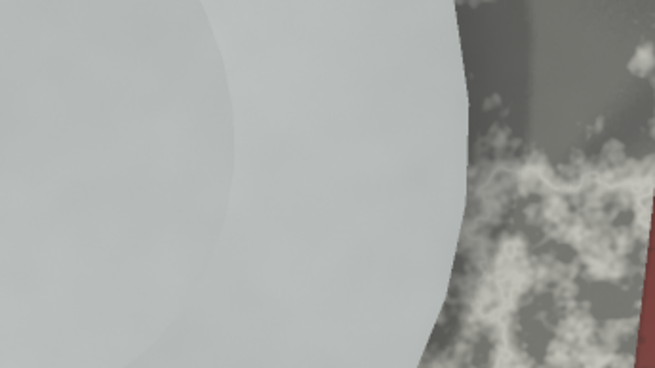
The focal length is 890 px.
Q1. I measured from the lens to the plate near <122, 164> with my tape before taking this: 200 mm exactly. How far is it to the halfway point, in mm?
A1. 100 mm

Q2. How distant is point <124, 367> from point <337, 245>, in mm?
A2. ~59 mm

